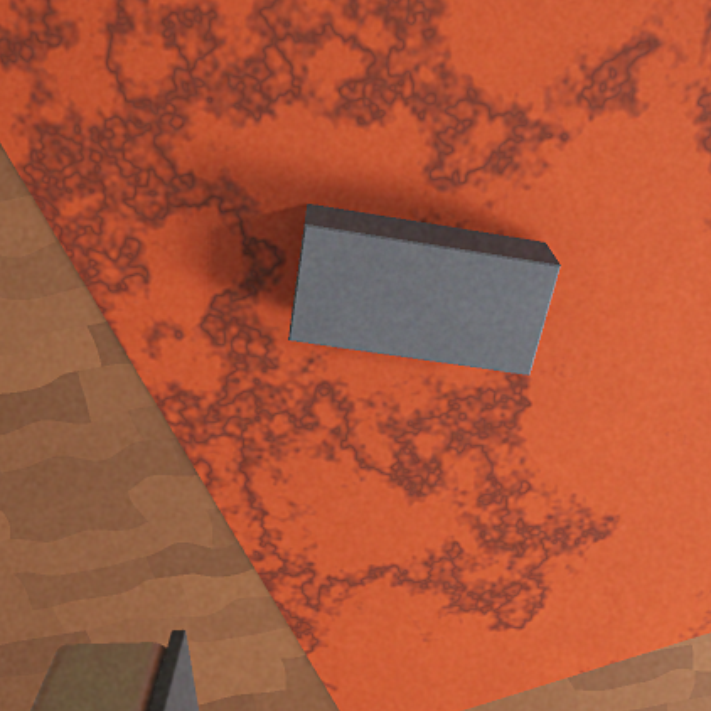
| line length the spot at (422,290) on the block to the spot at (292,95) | 6.7 centimeters. |
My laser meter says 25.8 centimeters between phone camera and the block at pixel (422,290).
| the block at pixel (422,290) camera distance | 25.8 centimeters. |
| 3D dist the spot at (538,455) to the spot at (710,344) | 6.8 centimeters. |
